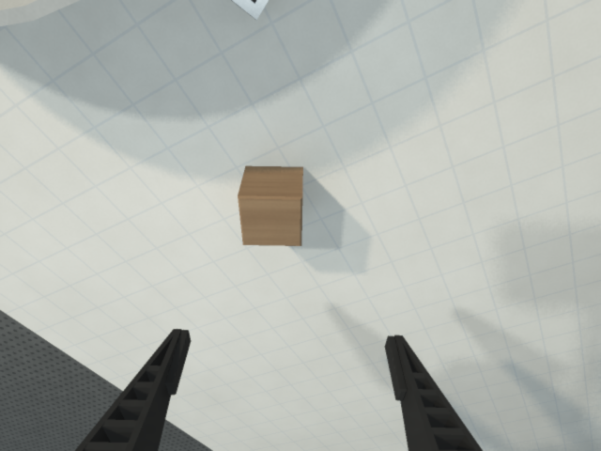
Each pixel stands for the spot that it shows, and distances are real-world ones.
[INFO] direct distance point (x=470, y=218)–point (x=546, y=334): 106 millimetres
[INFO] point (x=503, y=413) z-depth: 279 millimetres
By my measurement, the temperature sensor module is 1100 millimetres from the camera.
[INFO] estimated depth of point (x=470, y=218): 170 millimetres
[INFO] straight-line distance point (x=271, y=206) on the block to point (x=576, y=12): 116 millimetres
